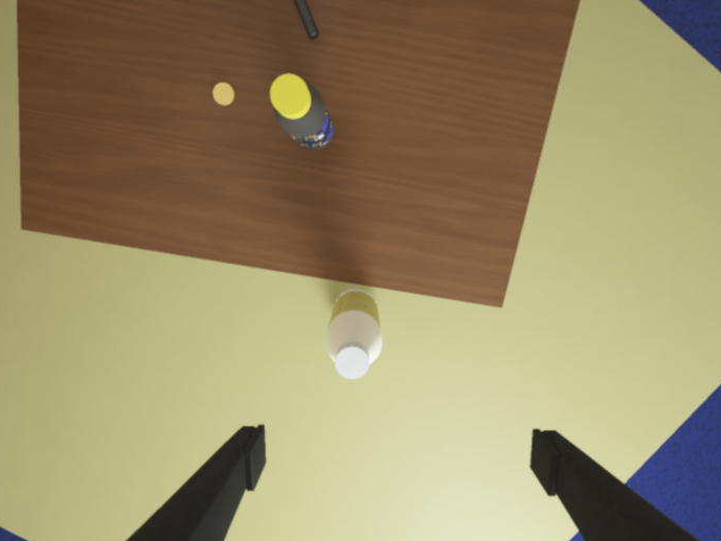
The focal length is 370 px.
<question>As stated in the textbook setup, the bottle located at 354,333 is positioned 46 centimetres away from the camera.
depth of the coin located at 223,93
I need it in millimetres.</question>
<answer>569 millimetres</answer>
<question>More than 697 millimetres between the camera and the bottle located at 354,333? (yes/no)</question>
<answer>no</answer>
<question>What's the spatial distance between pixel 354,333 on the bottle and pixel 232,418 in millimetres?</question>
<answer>370 millimetres</answer>
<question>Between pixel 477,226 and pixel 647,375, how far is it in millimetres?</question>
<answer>419 millimetres</answer>
